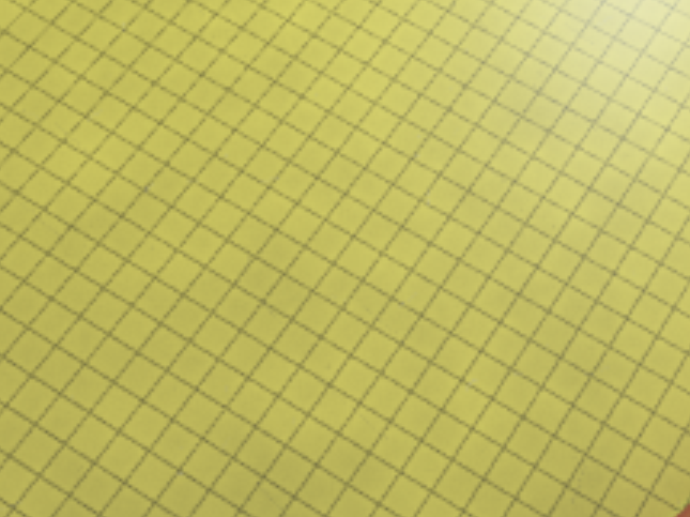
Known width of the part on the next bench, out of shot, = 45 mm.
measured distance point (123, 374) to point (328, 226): 98 mm
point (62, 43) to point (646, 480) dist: 313 mm
